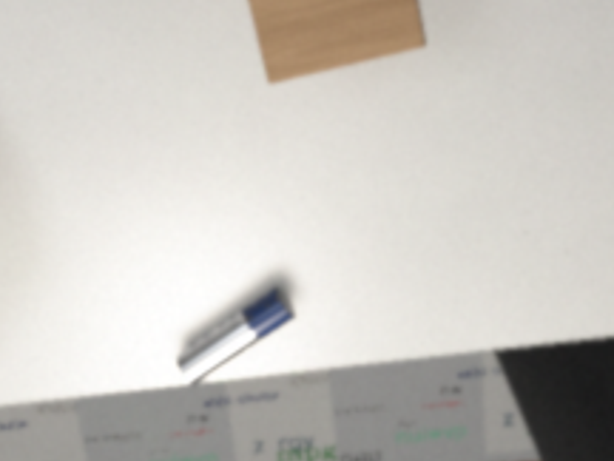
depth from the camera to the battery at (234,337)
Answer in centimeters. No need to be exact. around 44 cm
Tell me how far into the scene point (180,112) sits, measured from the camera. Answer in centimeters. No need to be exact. around 42 cm
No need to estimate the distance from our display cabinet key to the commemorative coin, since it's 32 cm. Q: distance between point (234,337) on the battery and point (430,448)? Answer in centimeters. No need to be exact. around 91 cm
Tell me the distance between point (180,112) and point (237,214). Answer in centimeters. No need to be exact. around 5 cm
